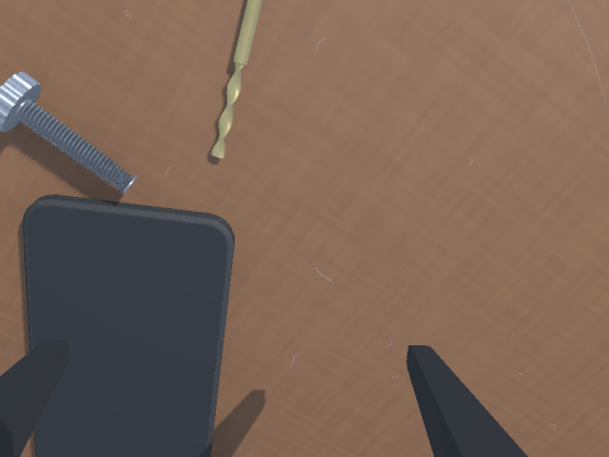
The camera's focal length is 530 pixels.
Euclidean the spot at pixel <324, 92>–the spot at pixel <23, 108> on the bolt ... 95 mm.
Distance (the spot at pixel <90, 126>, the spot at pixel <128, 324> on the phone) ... 74 mm.
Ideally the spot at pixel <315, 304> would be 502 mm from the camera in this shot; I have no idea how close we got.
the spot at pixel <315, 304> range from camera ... 204 mm.
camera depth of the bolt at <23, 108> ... 158 mm.
